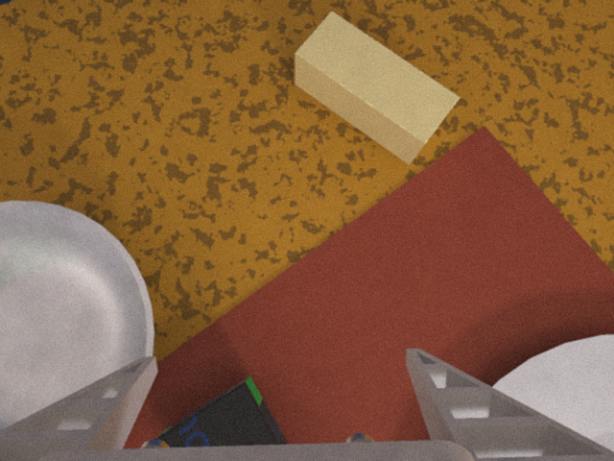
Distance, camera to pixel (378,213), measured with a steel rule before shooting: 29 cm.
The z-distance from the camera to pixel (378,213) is 29 cm.
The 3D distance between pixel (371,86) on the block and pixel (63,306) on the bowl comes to 25 cm.
